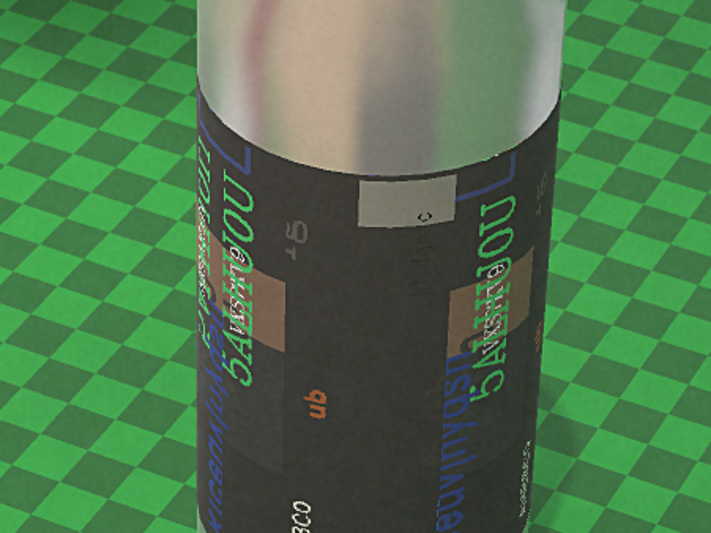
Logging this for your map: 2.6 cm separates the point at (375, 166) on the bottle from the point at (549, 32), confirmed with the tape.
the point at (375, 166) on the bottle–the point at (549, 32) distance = 2.6 cm
